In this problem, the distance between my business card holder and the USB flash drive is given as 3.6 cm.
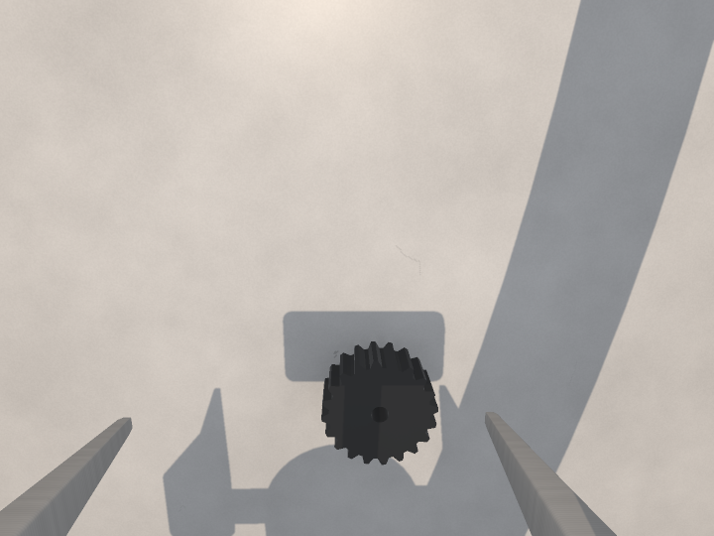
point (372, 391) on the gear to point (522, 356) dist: 7.1 cm
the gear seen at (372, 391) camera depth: 19.2 cm
